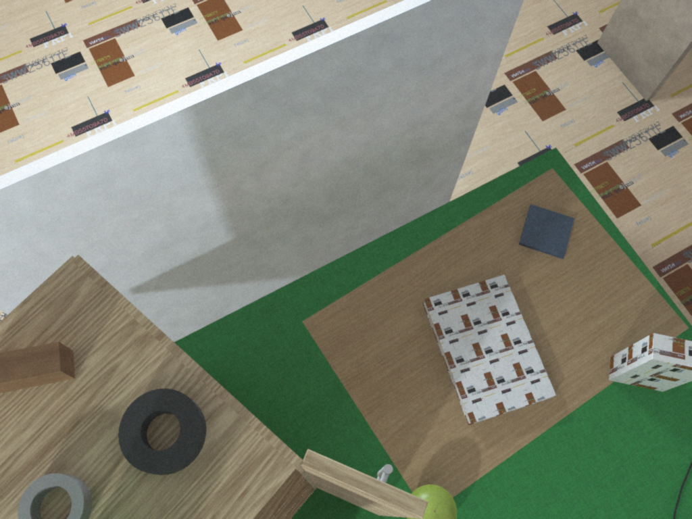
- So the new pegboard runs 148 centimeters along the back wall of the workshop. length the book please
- 22.7 centimeters
